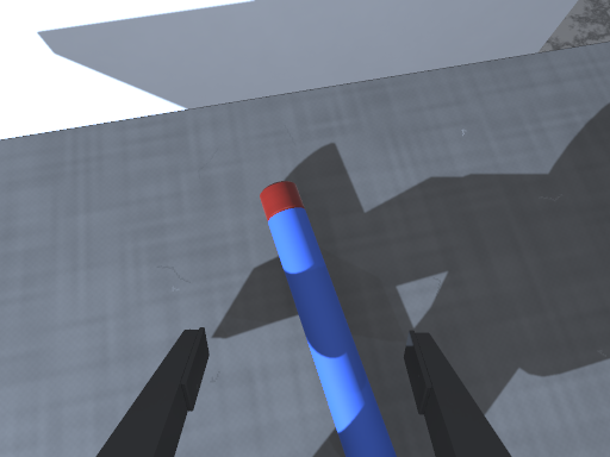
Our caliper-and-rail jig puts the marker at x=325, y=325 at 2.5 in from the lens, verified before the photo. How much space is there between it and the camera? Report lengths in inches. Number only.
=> 2.5
